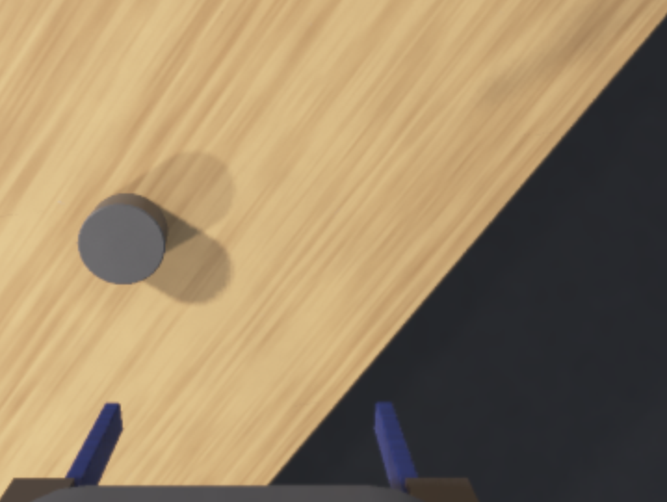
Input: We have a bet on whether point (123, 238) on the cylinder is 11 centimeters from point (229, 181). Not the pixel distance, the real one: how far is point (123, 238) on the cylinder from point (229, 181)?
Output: It comes to 6 centimeters.
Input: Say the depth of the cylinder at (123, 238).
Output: I'd say 22.4 centimeters.
